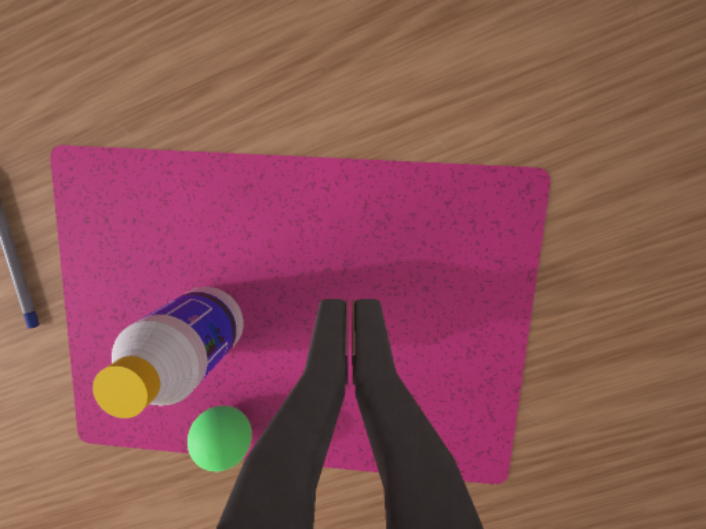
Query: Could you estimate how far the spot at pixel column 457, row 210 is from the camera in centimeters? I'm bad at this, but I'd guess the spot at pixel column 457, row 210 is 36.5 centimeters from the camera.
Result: about 30 centimeters
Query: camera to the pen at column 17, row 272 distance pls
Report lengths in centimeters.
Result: about 33.3 centimeters
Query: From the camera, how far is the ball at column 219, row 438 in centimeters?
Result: about 30.6 centimeters
